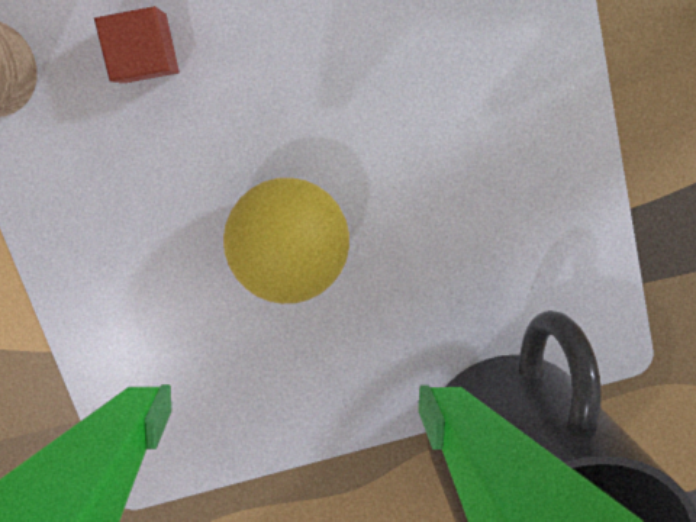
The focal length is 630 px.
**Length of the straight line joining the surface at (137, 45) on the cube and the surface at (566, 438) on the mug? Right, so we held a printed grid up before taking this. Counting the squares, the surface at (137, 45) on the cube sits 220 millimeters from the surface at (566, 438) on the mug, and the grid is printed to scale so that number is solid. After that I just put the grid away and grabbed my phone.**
220 millimeters

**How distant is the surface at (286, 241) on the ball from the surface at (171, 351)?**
101 millimeters

